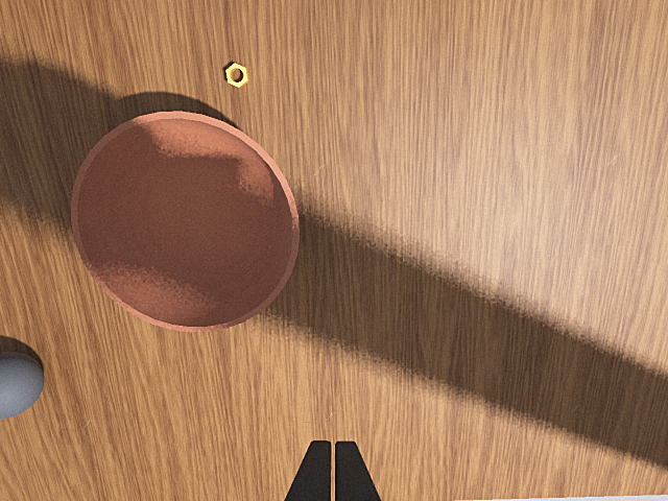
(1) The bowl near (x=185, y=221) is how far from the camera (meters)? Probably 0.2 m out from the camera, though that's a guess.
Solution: 0.233 m
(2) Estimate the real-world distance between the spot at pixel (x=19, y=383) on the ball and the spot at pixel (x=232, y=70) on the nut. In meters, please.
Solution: 0.201 m
